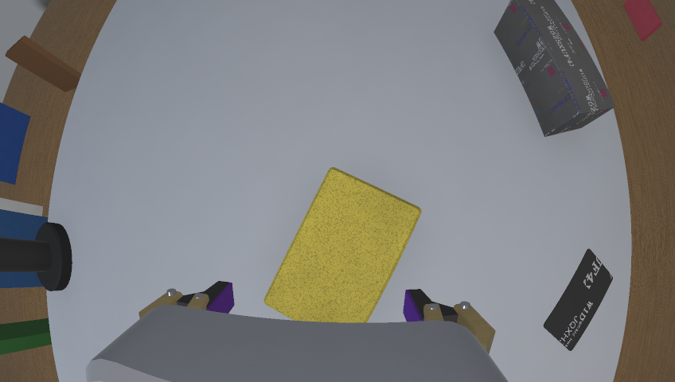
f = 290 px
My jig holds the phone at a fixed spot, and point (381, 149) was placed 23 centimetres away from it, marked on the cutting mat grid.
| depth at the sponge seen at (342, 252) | 18.1 centimetres |
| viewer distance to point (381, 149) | 23 centimetres |
